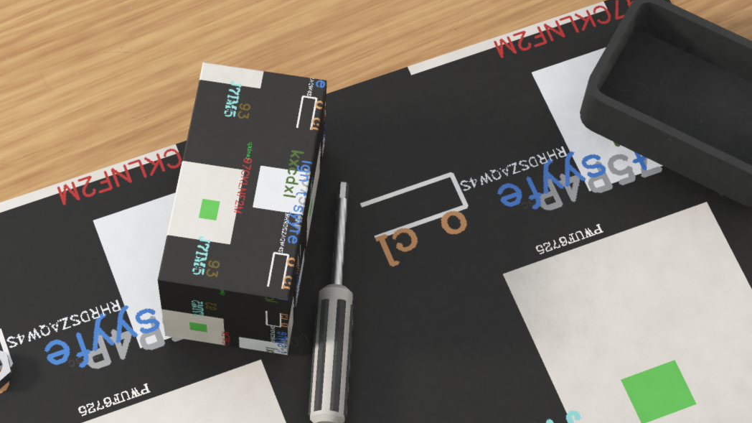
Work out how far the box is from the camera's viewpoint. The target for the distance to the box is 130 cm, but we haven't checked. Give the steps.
Actual size ≈ 7.5 cm
Opposite edges: (175, 195), (311, 219)
Apparent size = sqrt((311 - 175)^2 + (219 - 195)^2) = 138 px
Focal length ≈ 2100 px
Distance = focal length * actual size / apparent size = 2100 * 7.5 / 138 = 114.1 cm
